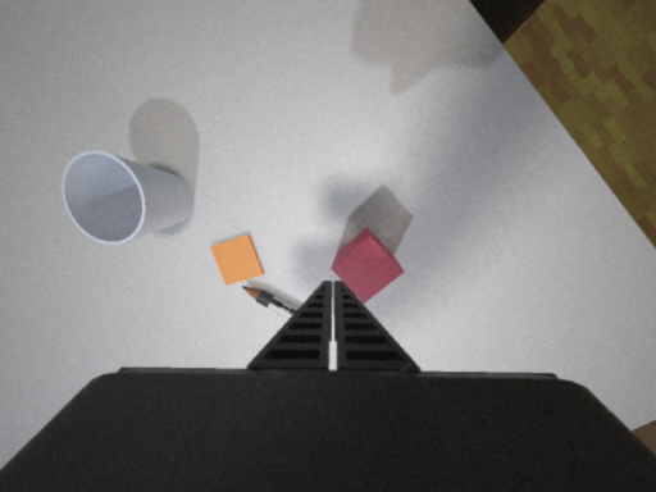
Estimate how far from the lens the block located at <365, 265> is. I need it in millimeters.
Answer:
211 millimeters.
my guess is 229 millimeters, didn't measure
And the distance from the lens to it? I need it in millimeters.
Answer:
211 millimeters.
